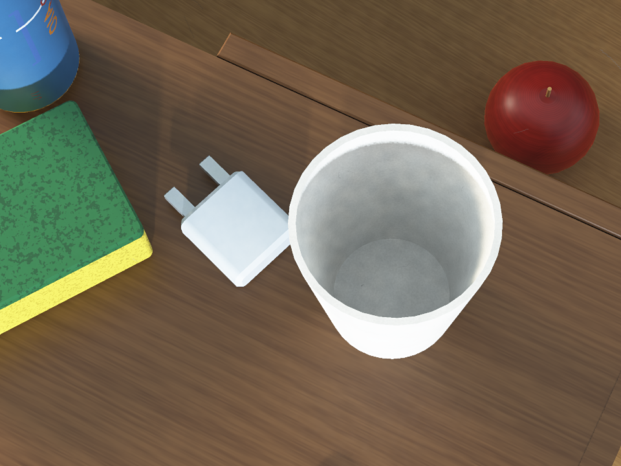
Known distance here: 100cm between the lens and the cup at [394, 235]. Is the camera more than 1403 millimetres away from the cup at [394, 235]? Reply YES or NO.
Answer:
NO
